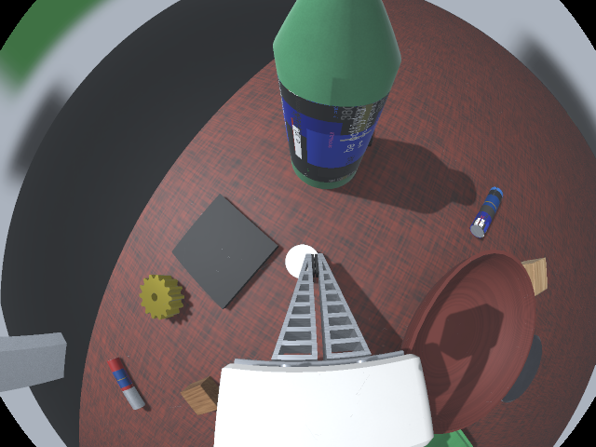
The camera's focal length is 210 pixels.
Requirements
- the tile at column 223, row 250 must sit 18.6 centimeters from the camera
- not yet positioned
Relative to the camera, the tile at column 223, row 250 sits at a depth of 17.2 centimeters.
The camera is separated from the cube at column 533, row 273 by 12.1 centimeters.
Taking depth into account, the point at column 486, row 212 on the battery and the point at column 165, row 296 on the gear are 31.3 centimeters apart.
